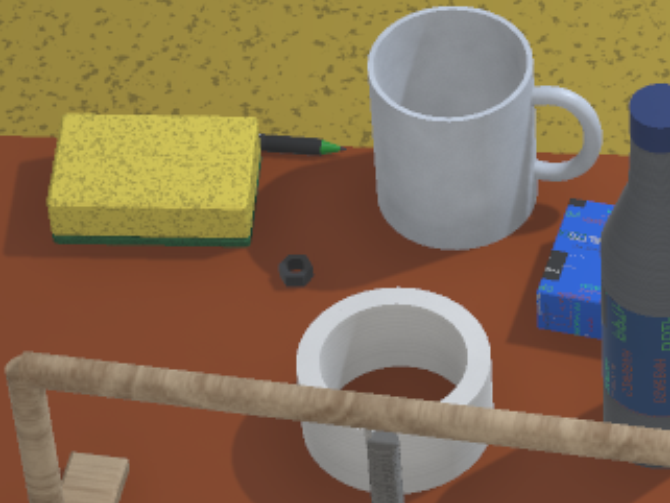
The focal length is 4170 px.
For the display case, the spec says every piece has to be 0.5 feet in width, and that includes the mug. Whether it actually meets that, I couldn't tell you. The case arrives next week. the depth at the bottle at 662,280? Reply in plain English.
In camera coordinates, the bottle at 662,280 has a depth of 6.7 feet.
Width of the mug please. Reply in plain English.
Width-wise, the mug comes in at 0.4 feet.
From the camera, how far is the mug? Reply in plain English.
Relative to the camera, the mug sits at a depth of 7.2 feet.
